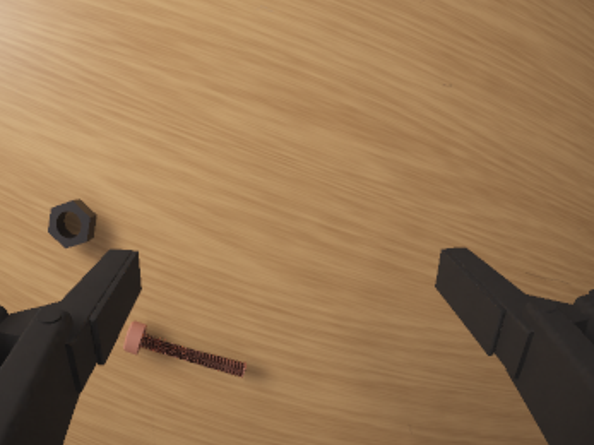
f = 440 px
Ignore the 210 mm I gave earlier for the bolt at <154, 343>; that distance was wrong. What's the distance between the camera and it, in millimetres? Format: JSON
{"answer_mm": 185}
